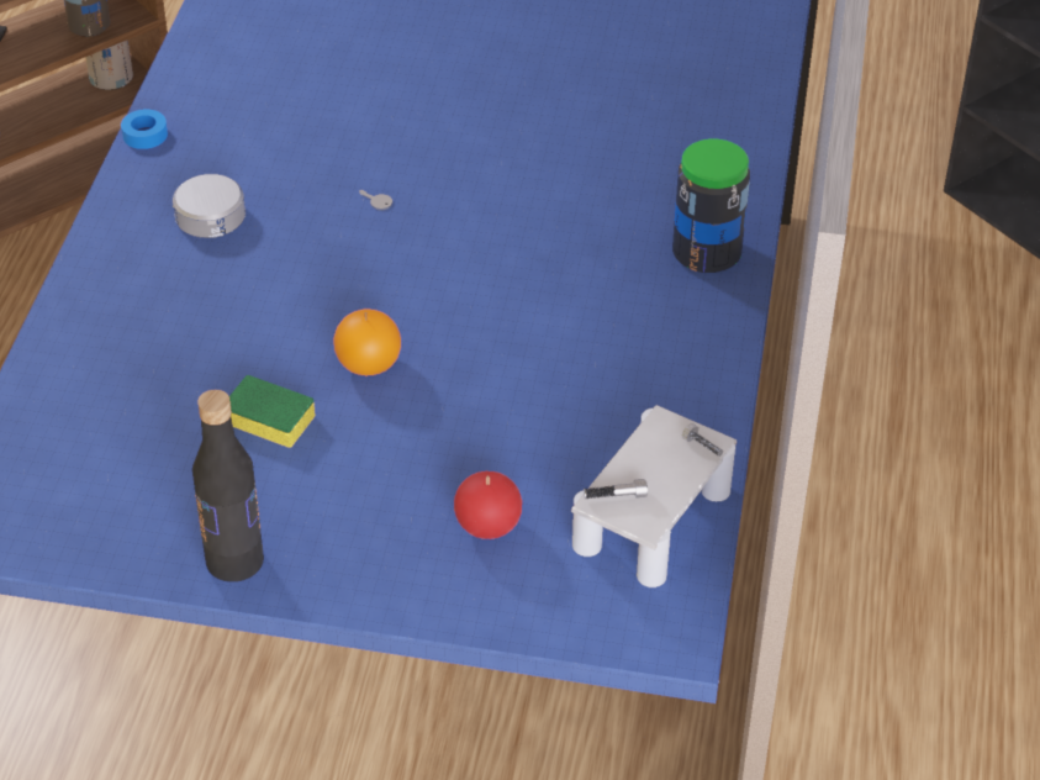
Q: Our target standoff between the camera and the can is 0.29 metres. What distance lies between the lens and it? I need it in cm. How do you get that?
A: Physical span: about 8.3 cm
Edge pixels: (174, 210), (243, 201)
Span in the image = sqrt((243 - 174)^2 + (210 - 201)^2) = 70 px
Focal length: about 2120 px
Depth = focal length * physical span / span in the image = 2120 * 8.3 / 70 = 251.4 cm
